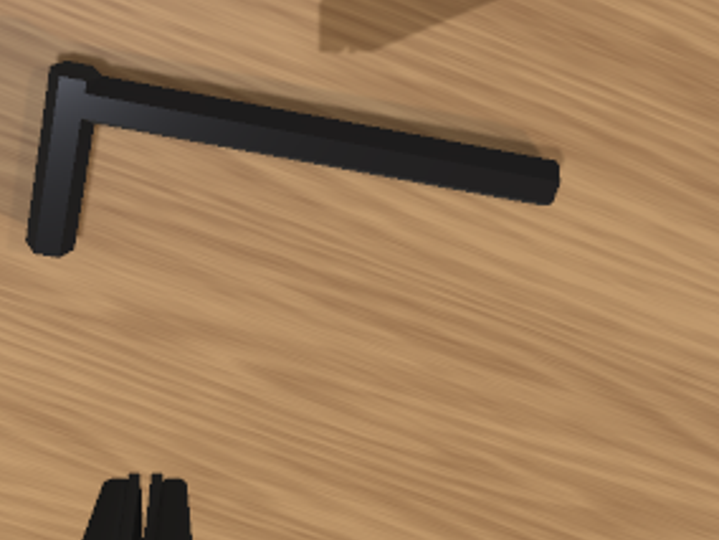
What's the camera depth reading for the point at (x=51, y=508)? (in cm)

22.9 centimeters

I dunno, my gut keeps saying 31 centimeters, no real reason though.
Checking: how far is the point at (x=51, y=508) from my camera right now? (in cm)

22.9 centimeters

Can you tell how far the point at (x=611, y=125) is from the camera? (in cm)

19.8 centimeters

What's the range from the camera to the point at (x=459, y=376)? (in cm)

22.2 centimeters

